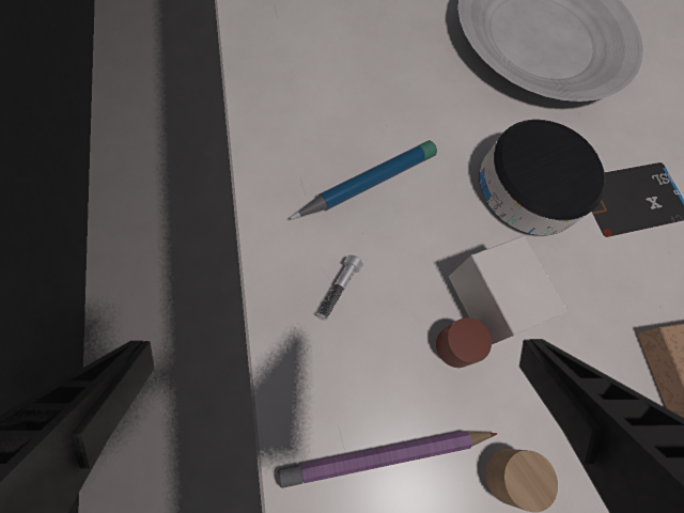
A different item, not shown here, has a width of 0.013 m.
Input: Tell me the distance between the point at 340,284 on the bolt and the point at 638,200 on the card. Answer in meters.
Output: 0.258 metres.
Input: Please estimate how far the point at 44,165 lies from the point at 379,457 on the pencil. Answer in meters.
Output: 0.8 metres.
